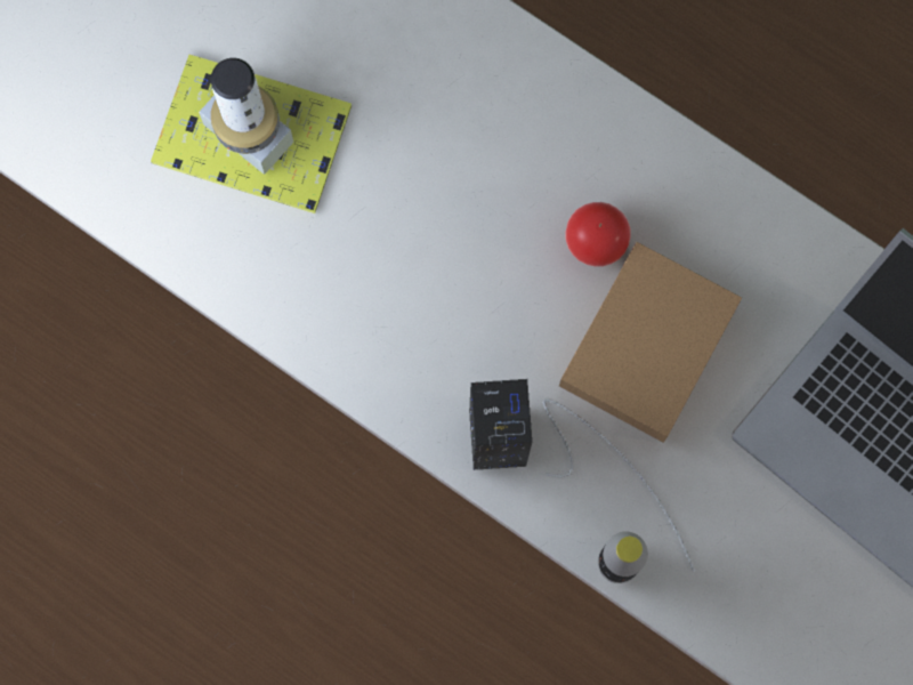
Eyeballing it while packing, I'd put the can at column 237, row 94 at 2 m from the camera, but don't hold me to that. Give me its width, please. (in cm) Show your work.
Distance ≈ 243.8 cm
Endpoints: (217, 101), (258, 87)
Size in pixels = sqrt((258 - 217)^2 + (101 - 87)^2) = 43 px
Focal length ≈ 2040 px
Physical size = distance * size in pixels / focal length = 243.8 * 43 / 2040 = 5.1 cm
